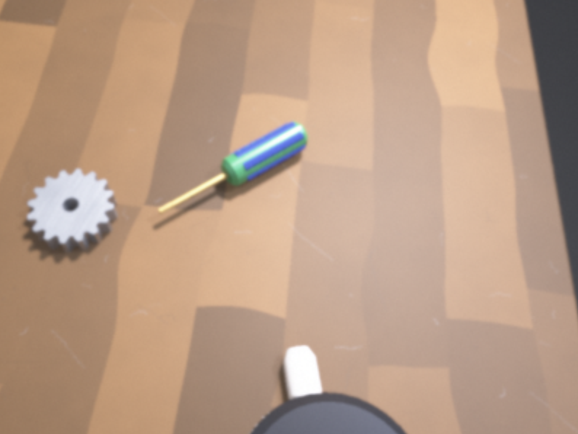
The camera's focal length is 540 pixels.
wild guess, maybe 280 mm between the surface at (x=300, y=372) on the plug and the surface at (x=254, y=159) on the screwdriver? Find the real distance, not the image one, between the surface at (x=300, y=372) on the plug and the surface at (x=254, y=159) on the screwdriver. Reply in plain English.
My estimate is 138 mm.
